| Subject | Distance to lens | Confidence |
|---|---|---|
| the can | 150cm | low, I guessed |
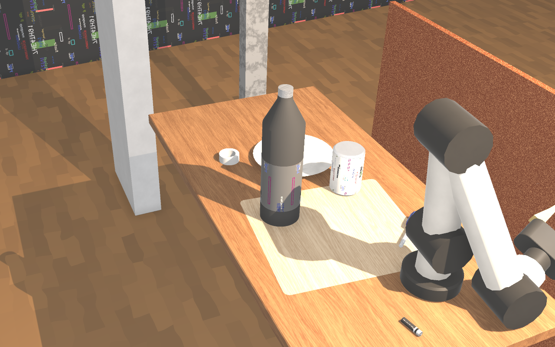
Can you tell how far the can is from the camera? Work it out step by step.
True size ≈ 7.1 cm
Opposite edges: (331, 166), (362, 170)
Size in pixels = sqrt((362 - 331)^2 + (170 - 166)^2) = 31 px
Focal length ≈ 640 px
Depth = focal length * true size / size in pixels = 640 * 7.1 / 31 = 146.6 cm
